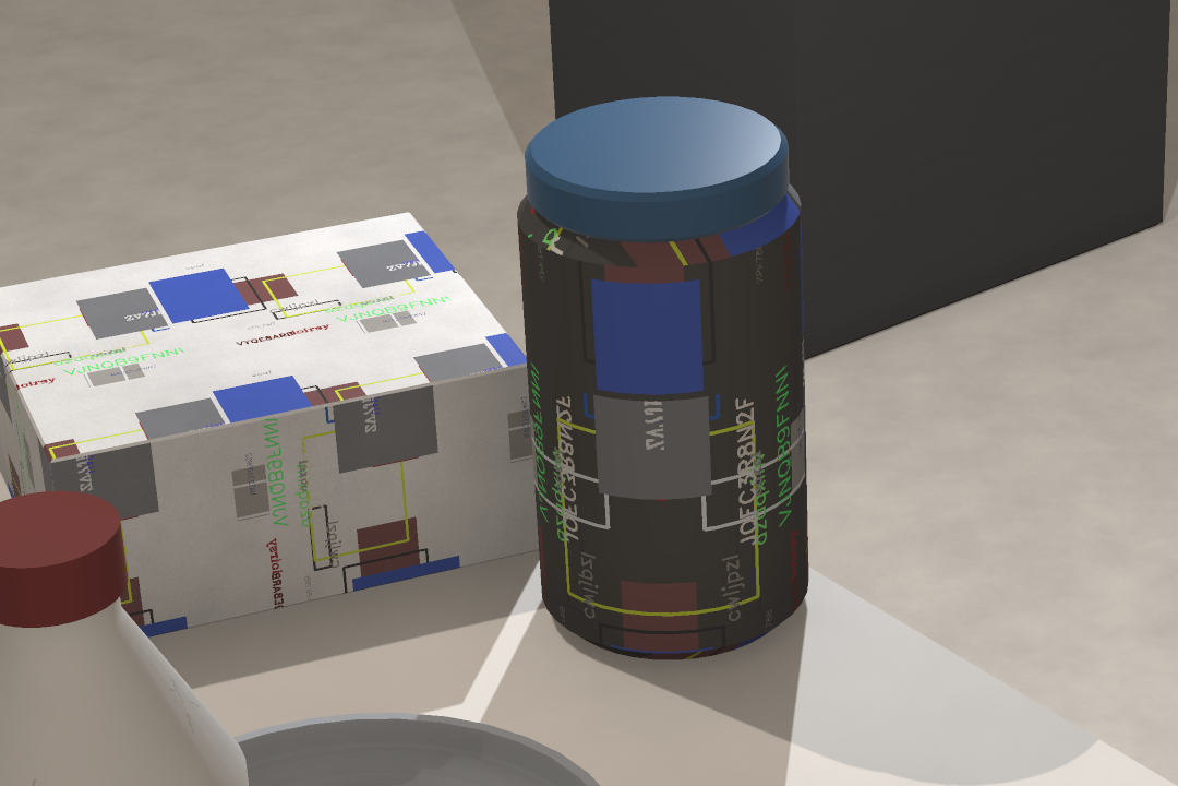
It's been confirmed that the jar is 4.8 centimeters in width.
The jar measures 4.8 centimeters across.
